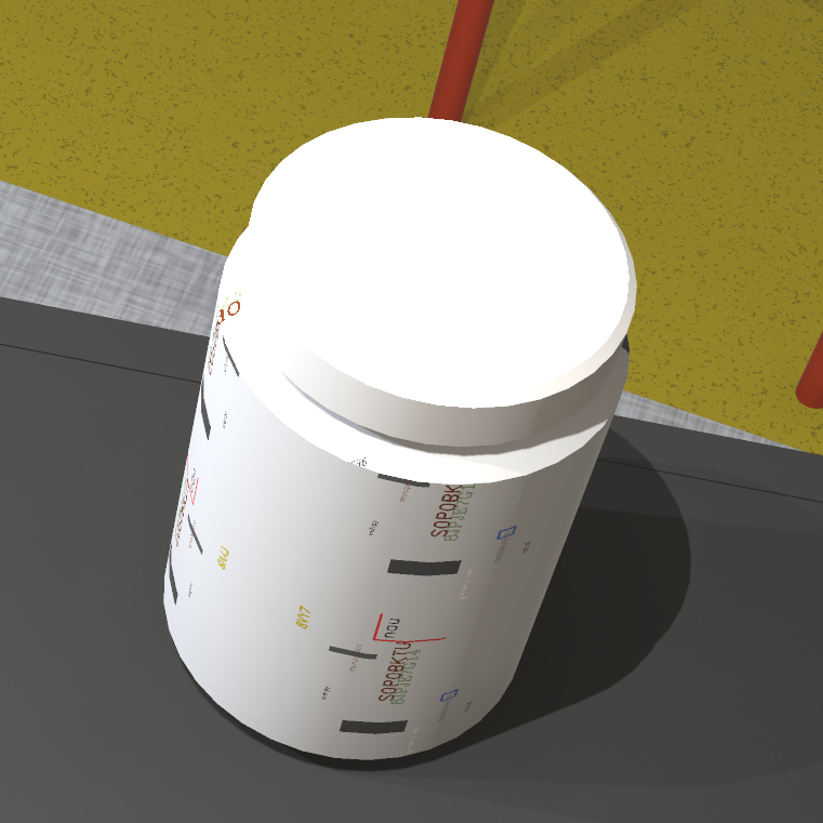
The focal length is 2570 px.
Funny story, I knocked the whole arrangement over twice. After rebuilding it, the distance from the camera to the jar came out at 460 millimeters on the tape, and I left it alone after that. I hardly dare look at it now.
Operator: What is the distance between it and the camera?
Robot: 460 millimeters
